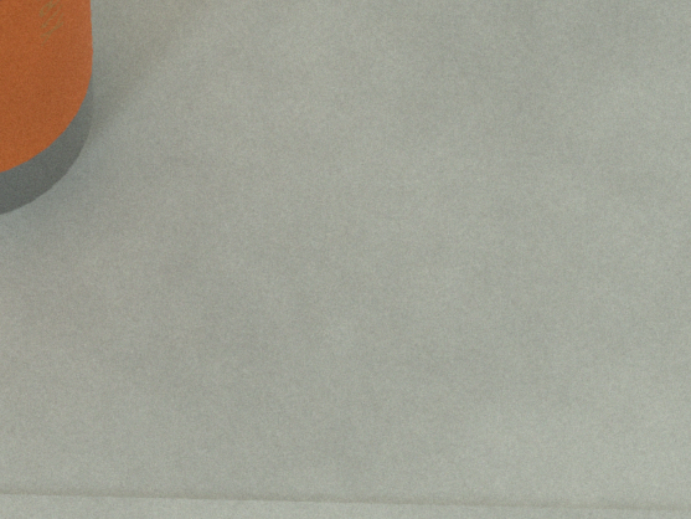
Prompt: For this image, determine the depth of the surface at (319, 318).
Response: Around 27.2 inches.

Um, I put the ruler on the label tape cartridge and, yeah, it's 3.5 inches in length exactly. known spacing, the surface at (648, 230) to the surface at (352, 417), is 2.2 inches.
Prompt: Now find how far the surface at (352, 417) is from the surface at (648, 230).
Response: 2.2 inches.

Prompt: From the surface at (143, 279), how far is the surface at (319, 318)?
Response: Around 1.1 inches.

